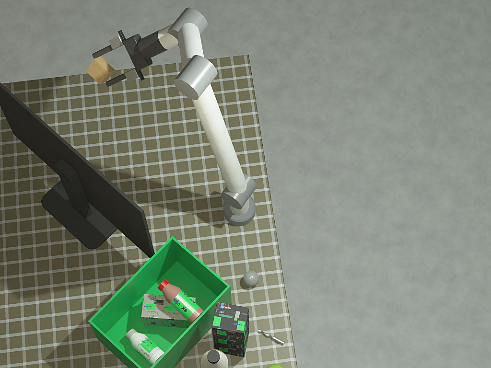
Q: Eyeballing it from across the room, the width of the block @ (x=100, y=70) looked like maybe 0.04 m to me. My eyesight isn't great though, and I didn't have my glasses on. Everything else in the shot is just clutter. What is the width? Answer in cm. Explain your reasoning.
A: Depth ~ 250.7 cm
Opposite edges: (91, 62), (108, 78)
Size in the image = sqrt((108 - 91)**2 + (78 - 62)**2) = 23 px
Focal length ~ 1010 px
Real size = depth * size in the image / focal length = 250.7 * 23 / 1010 = 5.7 cm
